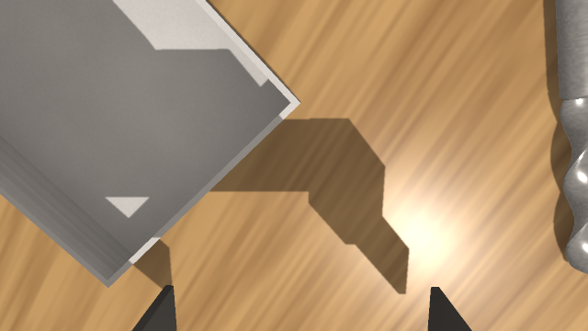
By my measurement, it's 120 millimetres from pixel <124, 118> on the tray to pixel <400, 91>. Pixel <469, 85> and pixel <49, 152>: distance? ~187 millimetres
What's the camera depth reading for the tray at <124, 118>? ~145 millimetres
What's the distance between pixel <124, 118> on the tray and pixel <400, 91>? 120 millimetres
